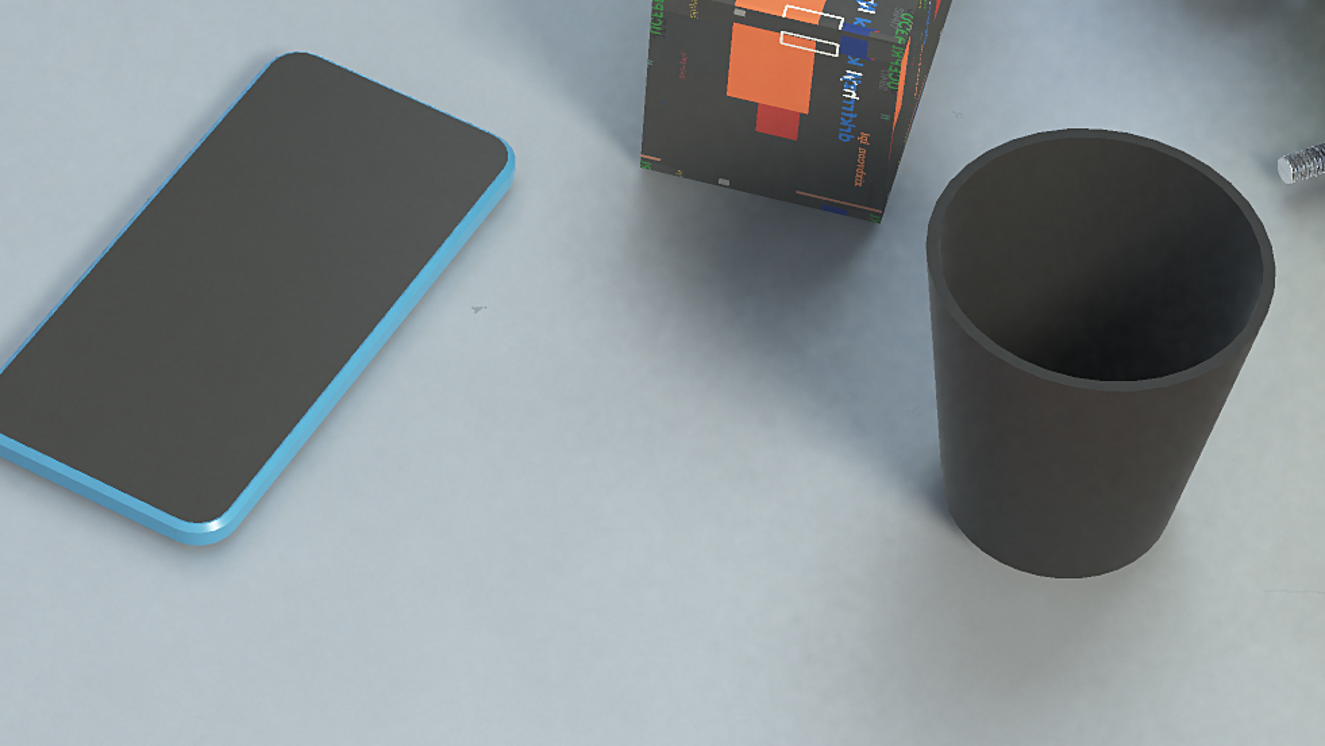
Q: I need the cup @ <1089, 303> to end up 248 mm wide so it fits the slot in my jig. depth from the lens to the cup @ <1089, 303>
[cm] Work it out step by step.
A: True span ≈ 7.9 cm
Edges: (928, 279), (1217, 416)
Span in pixels = √((1217 − 928)² + (416 − 279)²) = 320 px
Focal length ≈ 4670 px
Distance from the camera = focal length × true span ÷ span in pixels = 4670 × 7.9 ÷ 320 = 115.3 cm
